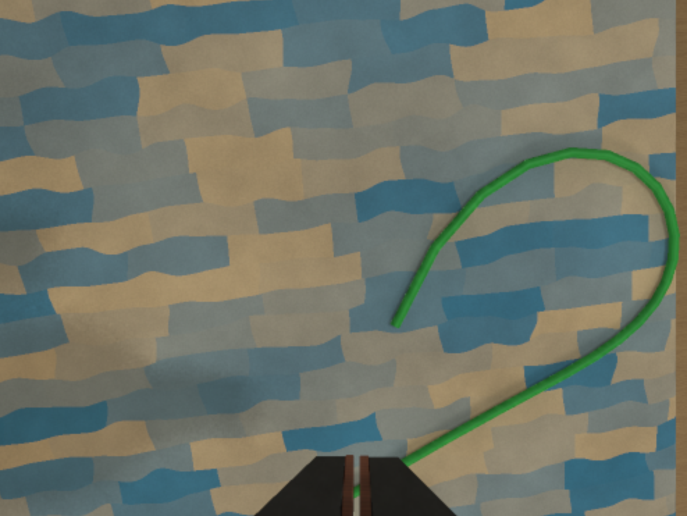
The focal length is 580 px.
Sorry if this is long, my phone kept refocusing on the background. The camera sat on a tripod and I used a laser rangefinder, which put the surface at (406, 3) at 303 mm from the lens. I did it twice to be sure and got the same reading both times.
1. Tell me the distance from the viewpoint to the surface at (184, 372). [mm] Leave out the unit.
325
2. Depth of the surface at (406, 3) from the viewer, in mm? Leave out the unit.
303
